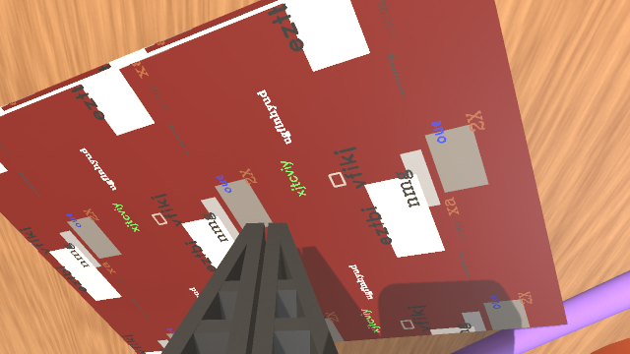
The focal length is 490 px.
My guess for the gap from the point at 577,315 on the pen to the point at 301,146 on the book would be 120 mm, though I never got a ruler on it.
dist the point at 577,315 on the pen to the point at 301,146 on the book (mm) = 106
